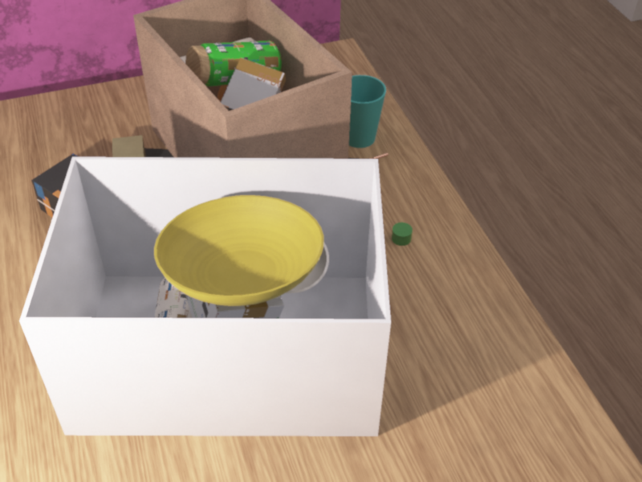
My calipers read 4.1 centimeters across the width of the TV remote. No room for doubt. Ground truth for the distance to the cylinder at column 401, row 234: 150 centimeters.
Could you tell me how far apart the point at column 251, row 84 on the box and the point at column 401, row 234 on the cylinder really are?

38.2 centimeters

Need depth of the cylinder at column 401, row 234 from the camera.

According to the information above, 150 centimeters.

